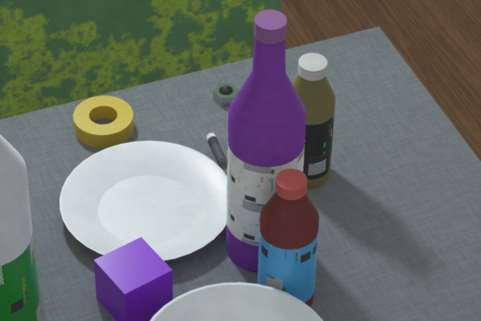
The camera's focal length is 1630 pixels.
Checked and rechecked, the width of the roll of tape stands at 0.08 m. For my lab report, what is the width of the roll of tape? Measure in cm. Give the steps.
Physical size ~ 8.0 cm (as stated)
Answer: 8.0 cm
